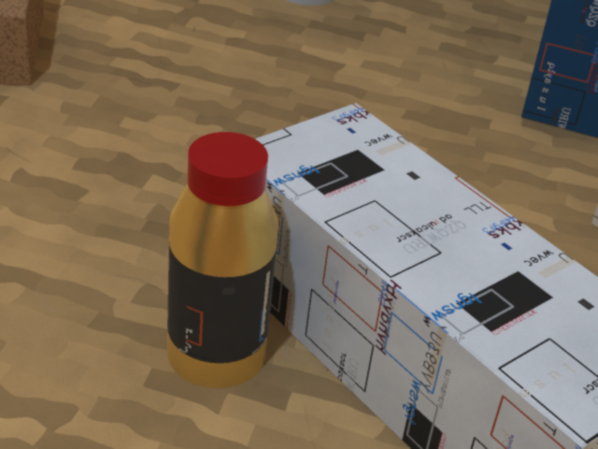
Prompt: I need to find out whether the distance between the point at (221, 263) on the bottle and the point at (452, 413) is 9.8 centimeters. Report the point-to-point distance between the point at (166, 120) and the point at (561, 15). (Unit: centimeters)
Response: Approximately 22.8 centimeters.

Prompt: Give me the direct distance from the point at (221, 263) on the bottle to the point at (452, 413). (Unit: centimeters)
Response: Close to 10.3 centimeters.

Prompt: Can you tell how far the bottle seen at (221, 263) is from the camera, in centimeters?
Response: The bottle seen at (221, 263) sits about 40.3 centimeters away.

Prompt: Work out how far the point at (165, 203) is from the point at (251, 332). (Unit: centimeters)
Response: About 13 centimeters.

